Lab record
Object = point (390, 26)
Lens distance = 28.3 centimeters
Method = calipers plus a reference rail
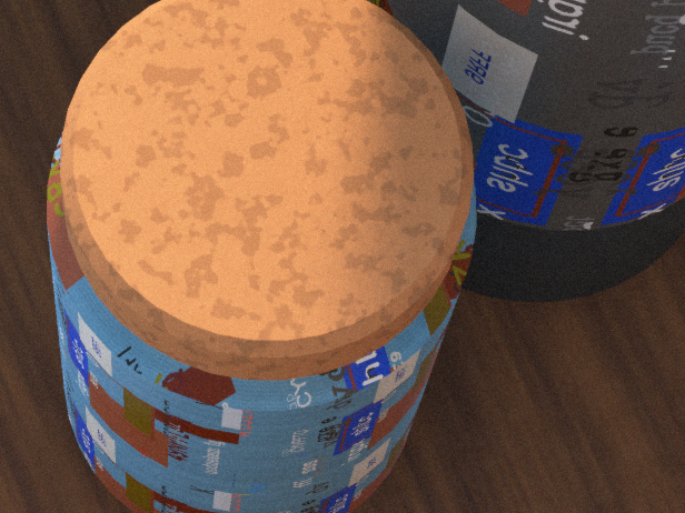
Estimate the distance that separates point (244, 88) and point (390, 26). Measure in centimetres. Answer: 1.8
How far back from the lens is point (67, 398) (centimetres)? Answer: 33.9
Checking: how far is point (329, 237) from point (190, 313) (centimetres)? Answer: 1.8
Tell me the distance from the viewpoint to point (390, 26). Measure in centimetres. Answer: 28.3
